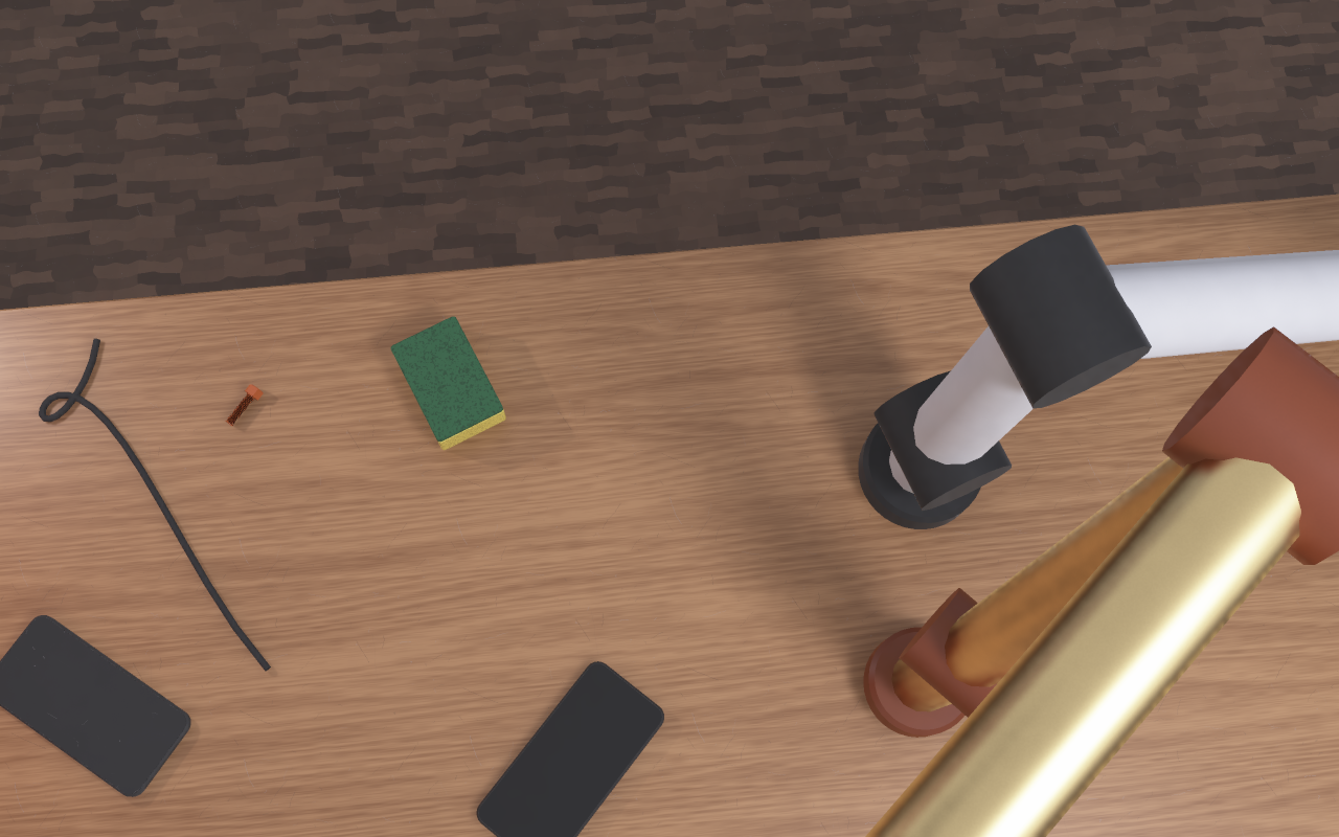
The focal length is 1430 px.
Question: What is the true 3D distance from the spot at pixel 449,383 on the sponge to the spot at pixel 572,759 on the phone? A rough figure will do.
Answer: 32cm

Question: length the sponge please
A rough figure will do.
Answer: 10cm

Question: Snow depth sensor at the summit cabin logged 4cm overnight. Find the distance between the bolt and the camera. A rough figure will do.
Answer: 120cm

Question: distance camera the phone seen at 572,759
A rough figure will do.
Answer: 113cm

